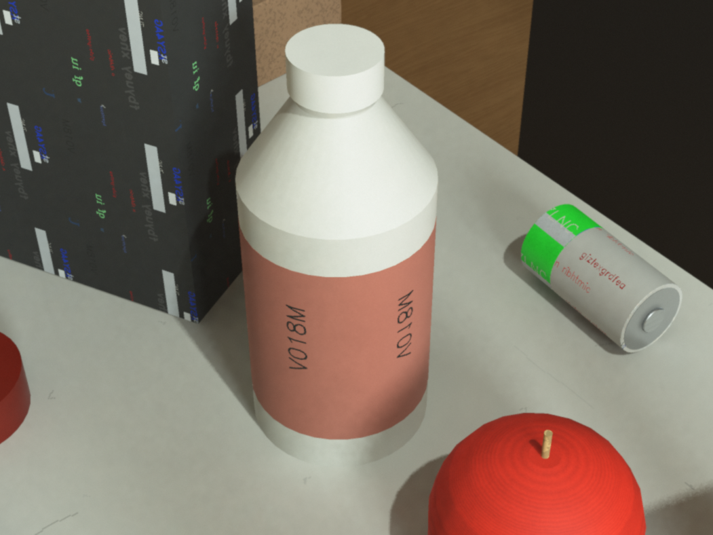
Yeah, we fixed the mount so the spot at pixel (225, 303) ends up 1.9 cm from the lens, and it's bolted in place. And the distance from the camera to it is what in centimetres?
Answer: I think there's been a mix-up: it looks like 52.1 cm, not 1.9 cm.
